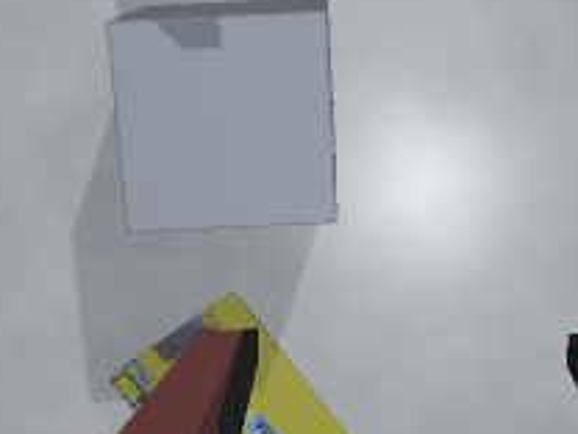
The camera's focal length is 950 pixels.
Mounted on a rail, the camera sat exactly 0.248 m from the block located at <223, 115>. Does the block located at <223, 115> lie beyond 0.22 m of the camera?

Yep

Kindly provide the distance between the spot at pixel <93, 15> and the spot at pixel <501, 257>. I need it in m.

0.154

